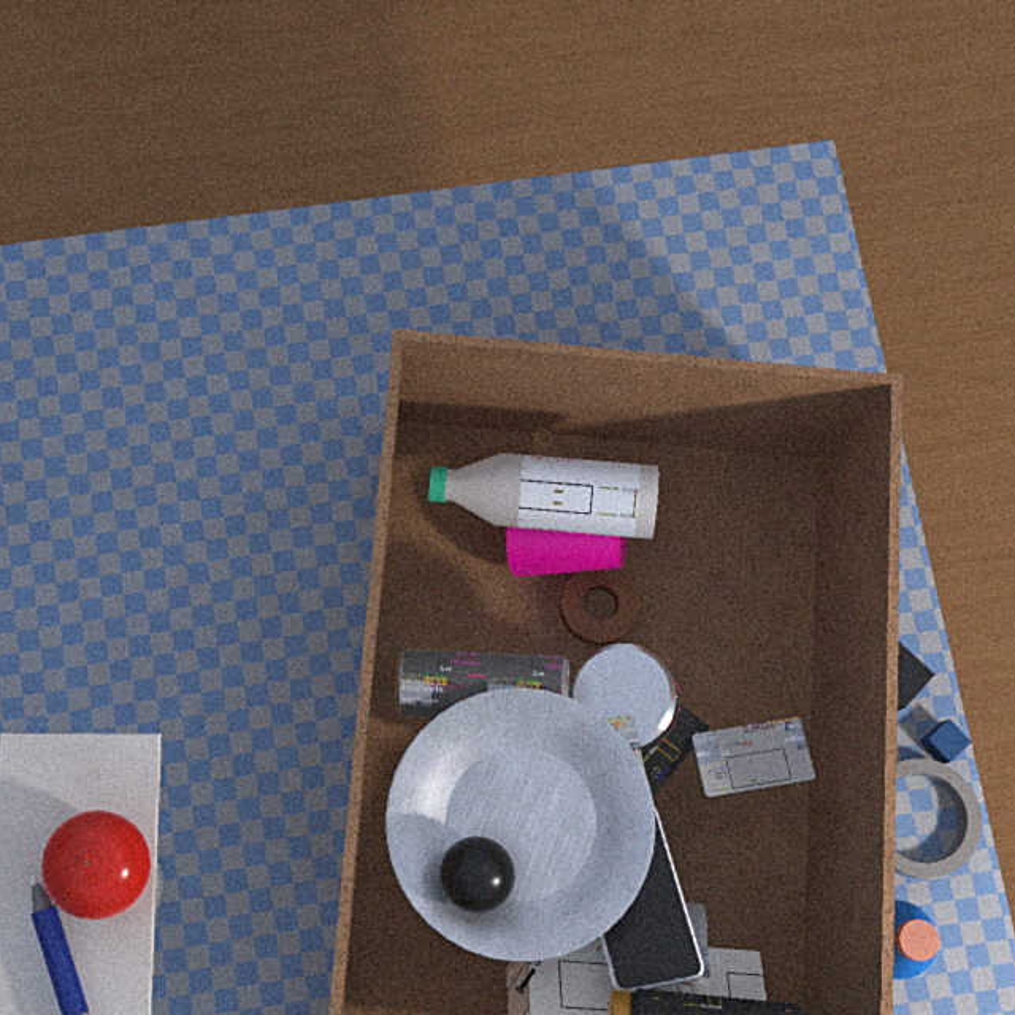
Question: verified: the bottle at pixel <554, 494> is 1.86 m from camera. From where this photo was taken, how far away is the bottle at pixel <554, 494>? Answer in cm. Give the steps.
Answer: Depth ≈ 186.0 cm (given)
Answer: 186.0 cm
